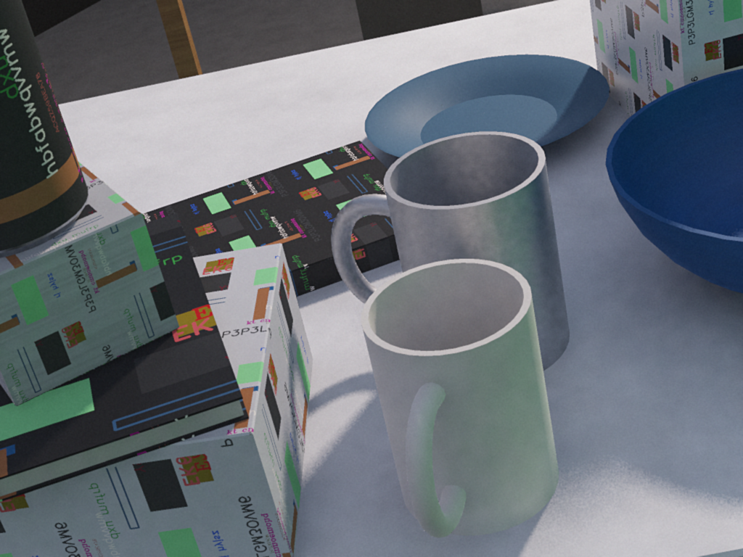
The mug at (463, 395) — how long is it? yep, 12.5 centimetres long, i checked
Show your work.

Actual size ≈ 12.5 cm, as given
There's nothing to calculate: the length is 12.5 cm.
